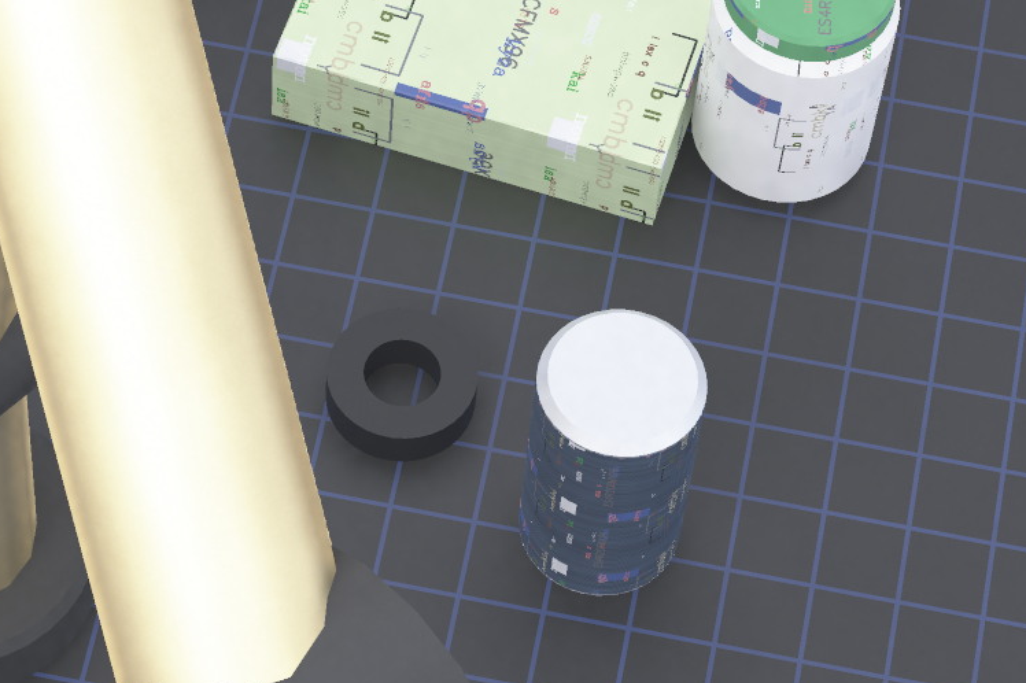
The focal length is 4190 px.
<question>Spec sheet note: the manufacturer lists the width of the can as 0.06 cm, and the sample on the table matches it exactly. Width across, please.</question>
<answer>I think there's been a mix-up: it looks like 0.06 m, not 0.06 cm.</answer>
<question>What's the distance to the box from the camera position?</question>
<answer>1.78 m</answer>
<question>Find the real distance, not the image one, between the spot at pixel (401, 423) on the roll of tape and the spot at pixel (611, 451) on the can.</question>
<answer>0.14 m</answer>
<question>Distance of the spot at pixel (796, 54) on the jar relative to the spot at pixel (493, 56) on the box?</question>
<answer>0.14 m</answer>
